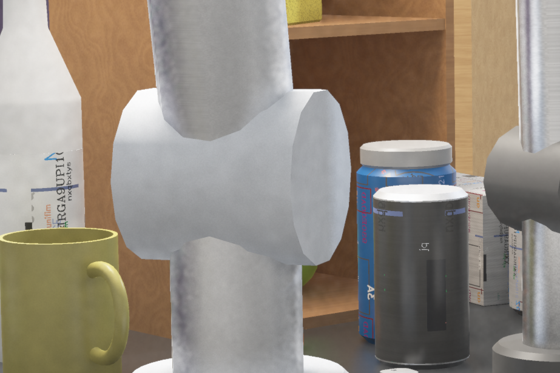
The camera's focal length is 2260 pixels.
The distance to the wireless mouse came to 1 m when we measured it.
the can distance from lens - 1.5 m
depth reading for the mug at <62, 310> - 1.5 m
